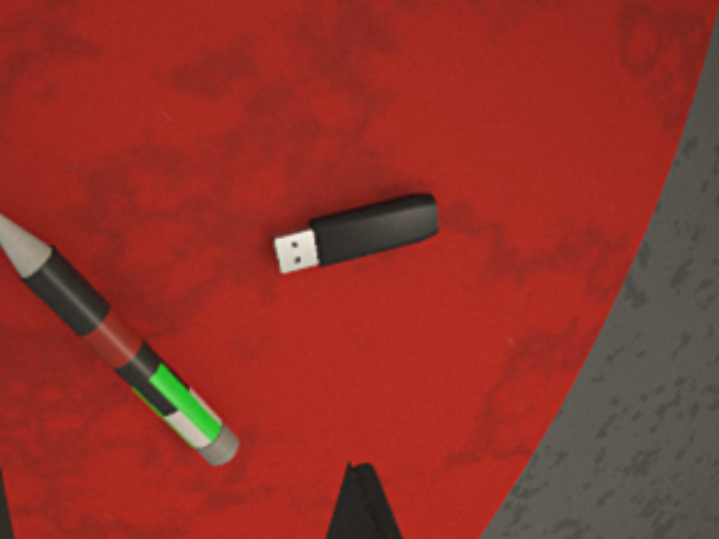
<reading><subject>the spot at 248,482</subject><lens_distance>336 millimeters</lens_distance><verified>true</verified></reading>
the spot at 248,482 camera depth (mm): 336
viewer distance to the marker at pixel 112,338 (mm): 248
